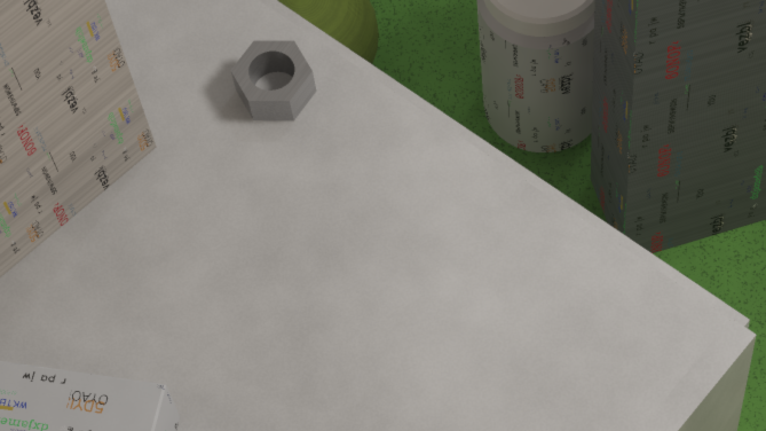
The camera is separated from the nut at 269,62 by 29 inches.
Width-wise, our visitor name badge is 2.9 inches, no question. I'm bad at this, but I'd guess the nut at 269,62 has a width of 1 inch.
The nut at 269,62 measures 1.1 inches across.
